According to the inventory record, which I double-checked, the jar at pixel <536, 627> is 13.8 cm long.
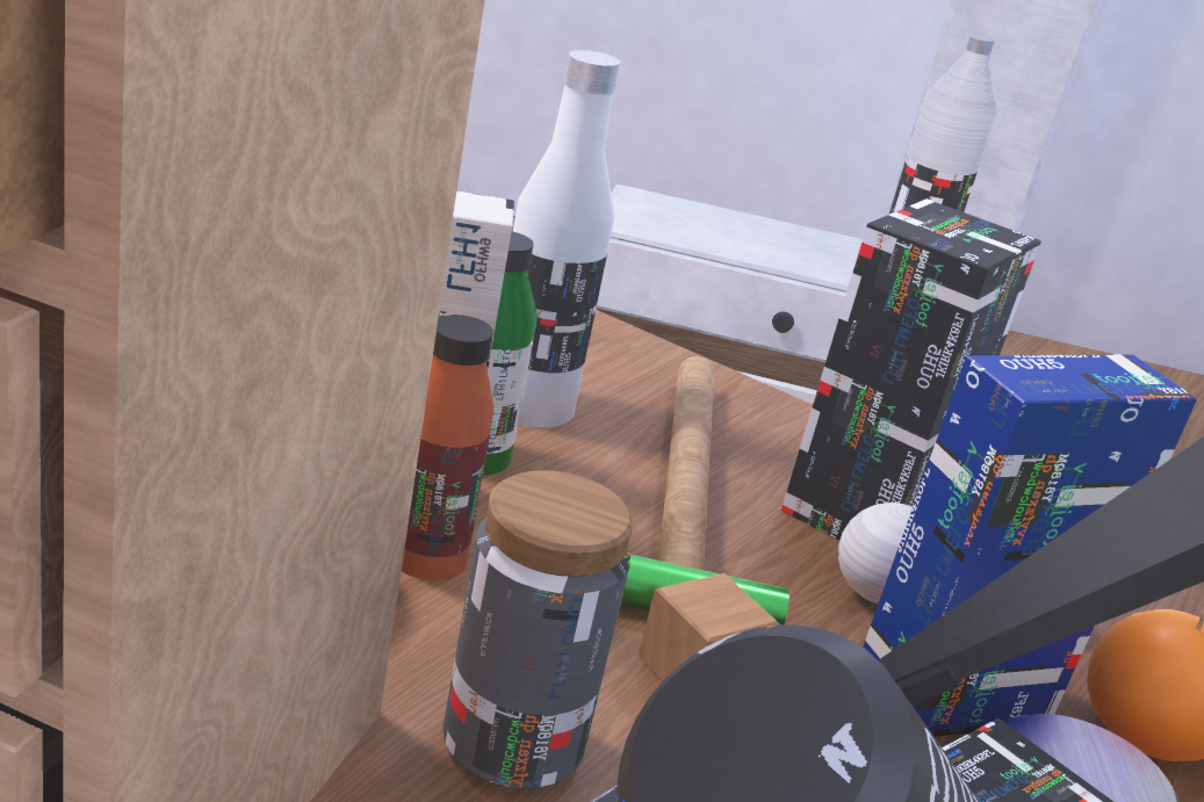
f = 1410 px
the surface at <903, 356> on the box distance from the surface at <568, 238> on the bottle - 20.4 cm
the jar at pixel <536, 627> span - 13.8 cm
